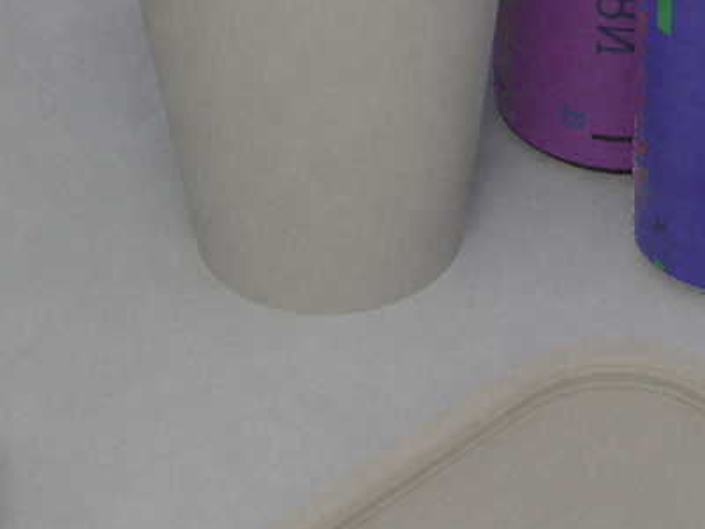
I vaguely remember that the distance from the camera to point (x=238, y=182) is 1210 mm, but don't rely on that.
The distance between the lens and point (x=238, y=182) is 884 mm.
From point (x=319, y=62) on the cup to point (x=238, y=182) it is 47 mm.
